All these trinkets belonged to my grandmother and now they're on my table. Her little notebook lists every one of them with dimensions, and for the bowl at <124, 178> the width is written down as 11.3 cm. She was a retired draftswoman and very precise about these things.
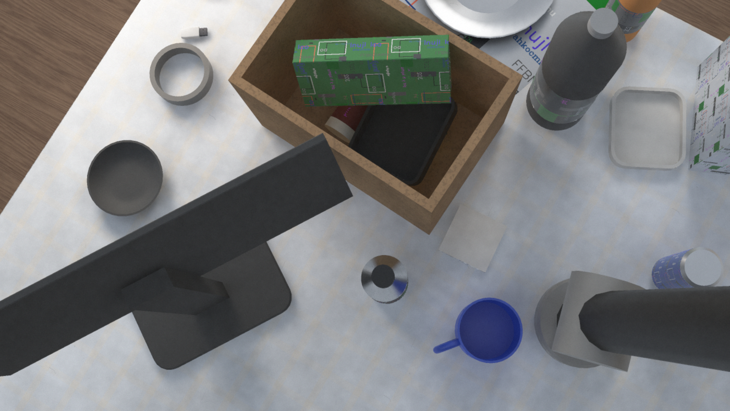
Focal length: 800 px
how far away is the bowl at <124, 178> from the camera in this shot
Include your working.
Physical span = 11.3 cm (your figure)
Endpoints: (90, 195), (159, 160)
Apparent span = √((159 − 90)² + (195 − 160)²) = 77 px
Depth = focal length × physical span ÷ apparent span = 800 × 11.3 ÷ 77 = 117.4 cm
